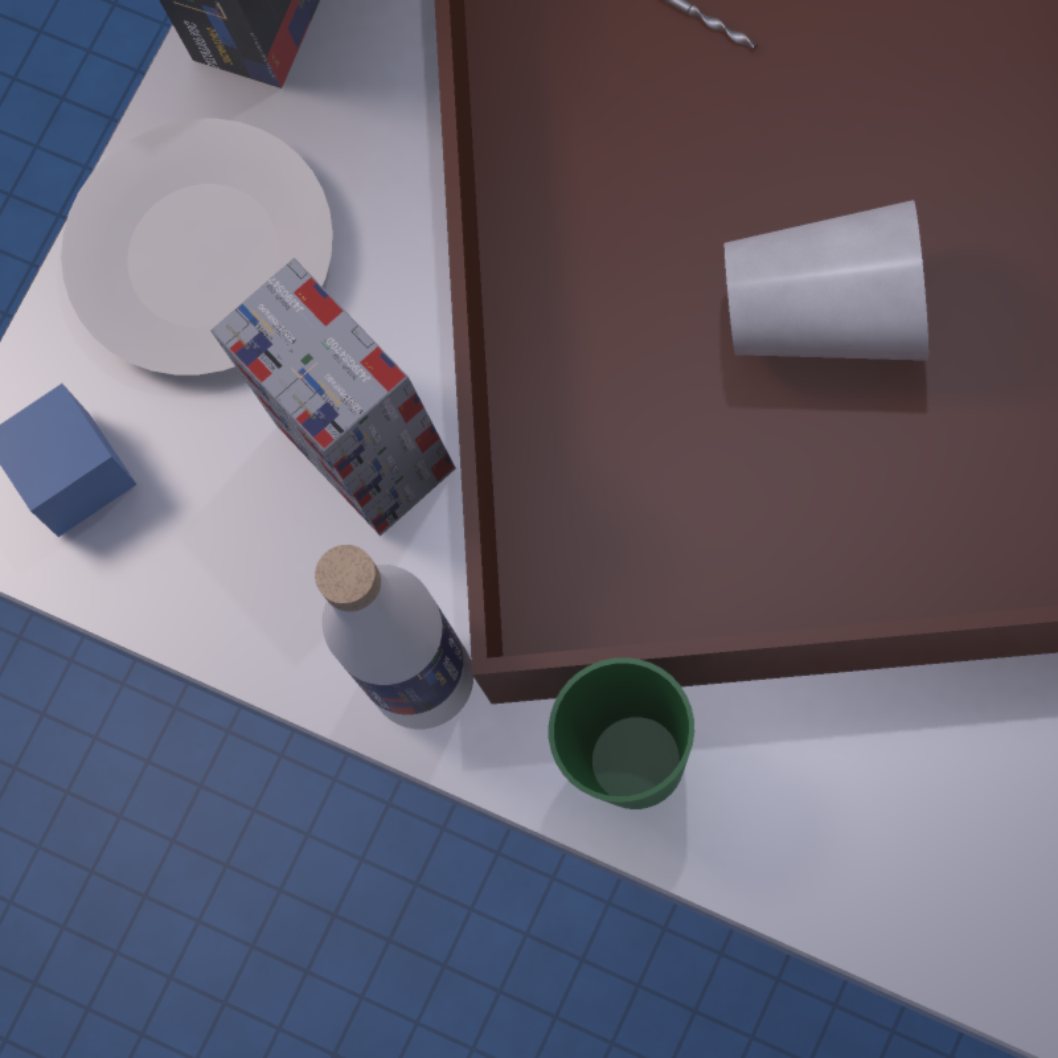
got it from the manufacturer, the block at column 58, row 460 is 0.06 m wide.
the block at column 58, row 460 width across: 0.06 m
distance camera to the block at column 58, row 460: 1.67 m
